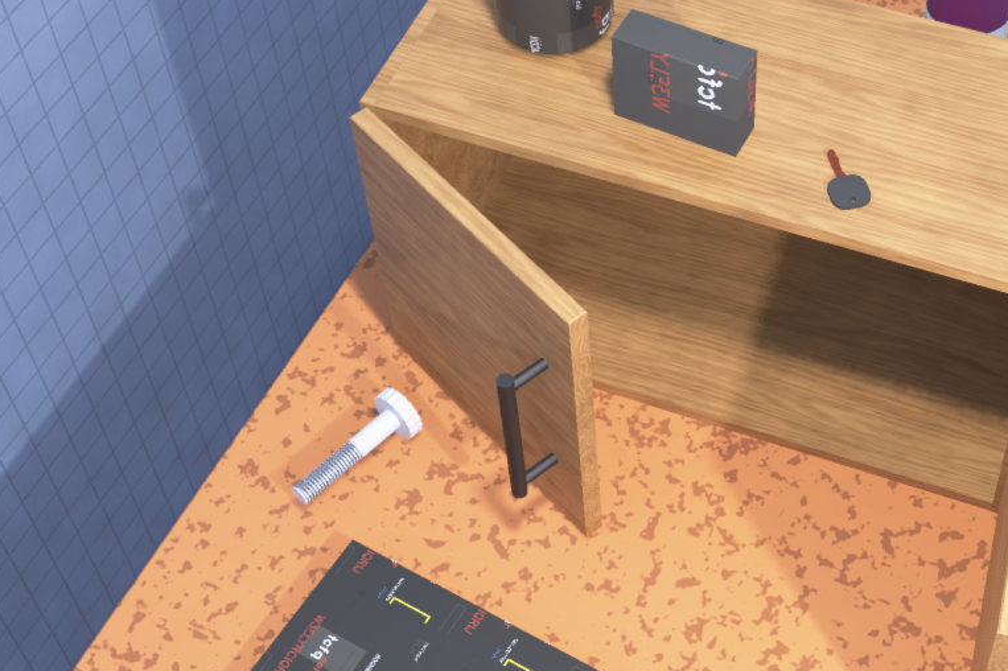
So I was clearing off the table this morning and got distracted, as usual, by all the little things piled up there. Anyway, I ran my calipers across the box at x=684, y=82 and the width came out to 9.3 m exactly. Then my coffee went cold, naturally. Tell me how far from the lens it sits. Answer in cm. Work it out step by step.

9.3 m can't be right, so I'll go by the picture.
True span ≈ 9.3 cm
Edge pixels: (611, 59), (754, 106)
Apparent span = sqrt((754 - 611)^2 + (106 - 59)^2) = 151 px
Focal length ≈ 1800 px
Depth = focal length * true span / apparent span = 1800 * 9.3 / 151 = 110.9 cm
